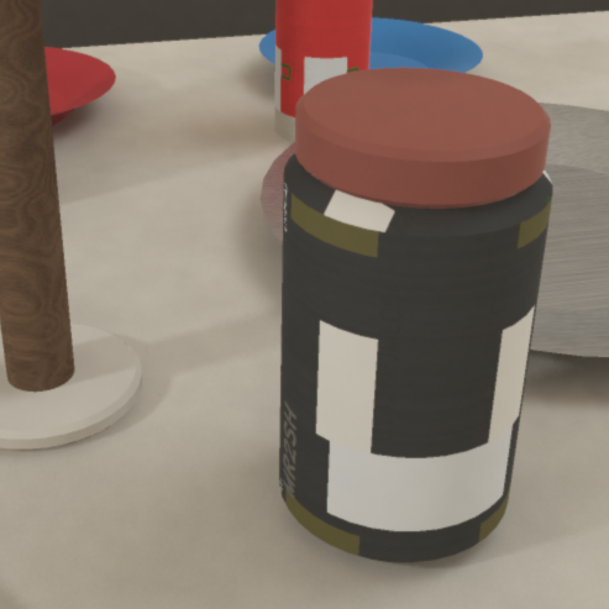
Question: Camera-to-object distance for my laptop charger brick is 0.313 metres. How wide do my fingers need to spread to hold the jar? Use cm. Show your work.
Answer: Distance ≈ 28.0 cm
Edge pixels: (282, 313), (534, 316)
Span in the image = sqrt((534 - 282)^2 + (316 - 313)^2) = 252 px
Focal length ≈ 1050 px
Physical span = distance * span in the image / focal length = 28.0 * 252 / 1050 = 6.7 cm
